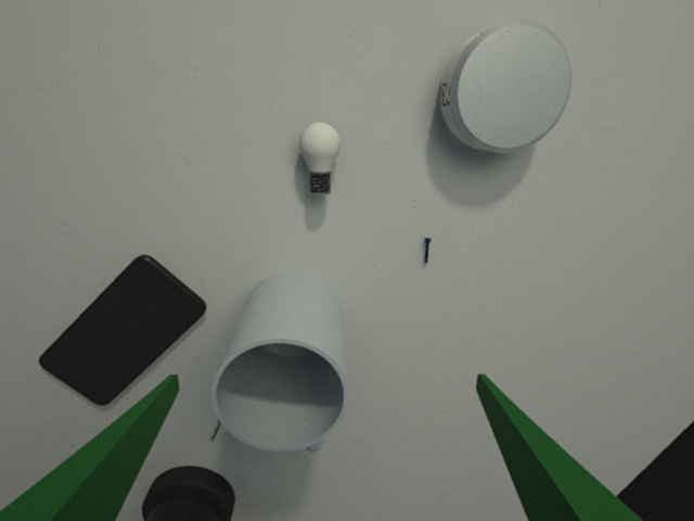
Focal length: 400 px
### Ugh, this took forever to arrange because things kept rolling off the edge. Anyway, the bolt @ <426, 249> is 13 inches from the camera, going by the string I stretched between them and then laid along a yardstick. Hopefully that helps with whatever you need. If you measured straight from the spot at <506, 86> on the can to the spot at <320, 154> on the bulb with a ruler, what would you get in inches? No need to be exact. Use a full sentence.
A string stretched from the spot at <506, 86> on the can to the spot at <320, 154> on the bulb would measure 5 inches.

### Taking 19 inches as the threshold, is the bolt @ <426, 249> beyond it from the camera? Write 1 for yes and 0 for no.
0

